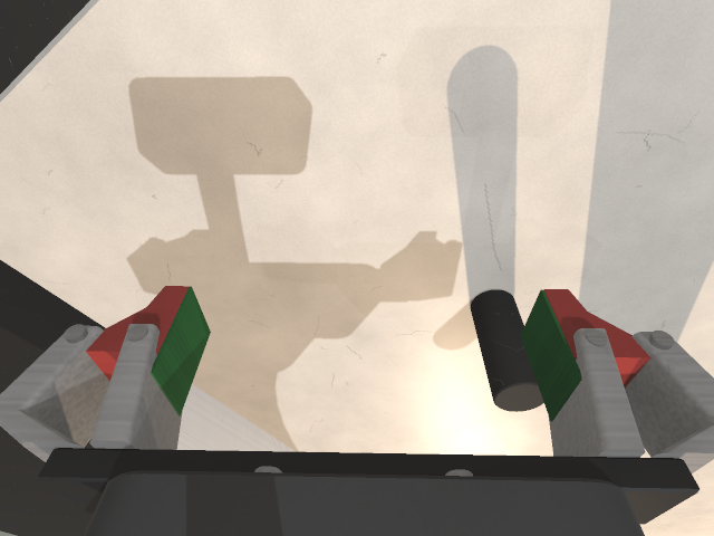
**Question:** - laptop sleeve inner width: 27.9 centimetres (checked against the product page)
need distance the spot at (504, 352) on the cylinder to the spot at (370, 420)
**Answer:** 15.9 centimetres.

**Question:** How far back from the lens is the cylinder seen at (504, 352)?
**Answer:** 18 centimetres.

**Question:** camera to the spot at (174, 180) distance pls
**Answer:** 17.2 centimetres.

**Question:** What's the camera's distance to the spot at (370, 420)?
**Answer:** 30.5 centimetres.

